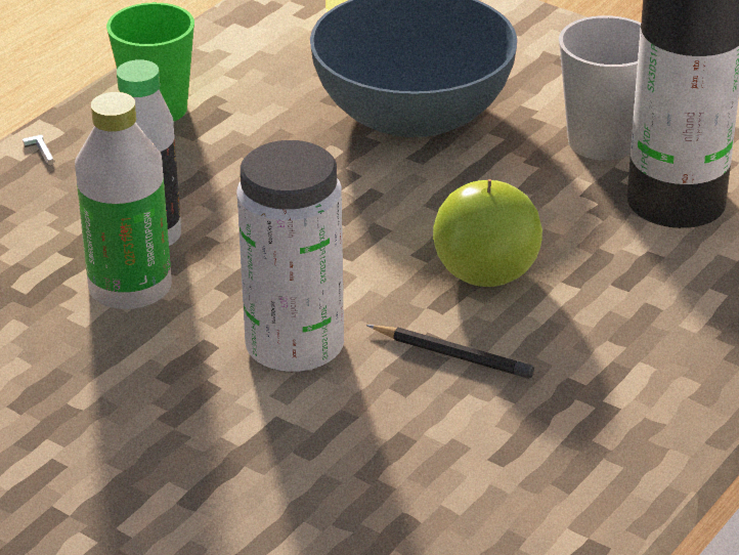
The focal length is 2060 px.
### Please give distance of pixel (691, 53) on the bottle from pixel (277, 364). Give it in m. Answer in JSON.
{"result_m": 0.37}

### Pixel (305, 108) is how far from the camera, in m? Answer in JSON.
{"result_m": 1.69}

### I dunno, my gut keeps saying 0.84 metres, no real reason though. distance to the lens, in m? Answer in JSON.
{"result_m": 1.69}

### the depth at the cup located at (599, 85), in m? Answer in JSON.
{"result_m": 1.57}

